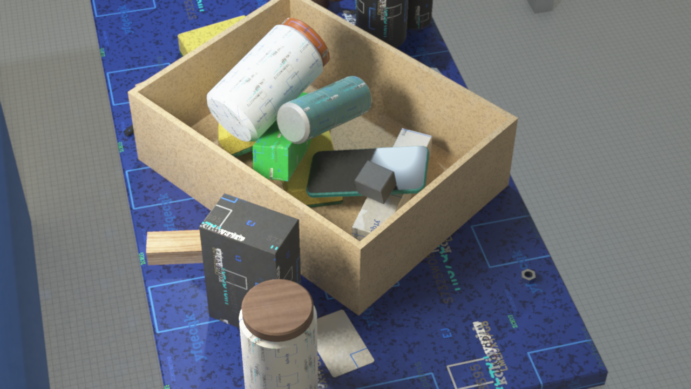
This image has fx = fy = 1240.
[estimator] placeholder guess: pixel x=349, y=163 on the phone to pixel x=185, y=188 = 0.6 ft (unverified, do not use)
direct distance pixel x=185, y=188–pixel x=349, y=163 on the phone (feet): 0.7
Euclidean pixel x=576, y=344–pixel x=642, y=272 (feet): 4.2
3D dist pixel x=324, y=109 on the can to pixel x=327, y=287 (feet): 0.7
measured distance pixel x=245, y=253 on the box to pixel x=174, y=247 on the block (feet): 0.6
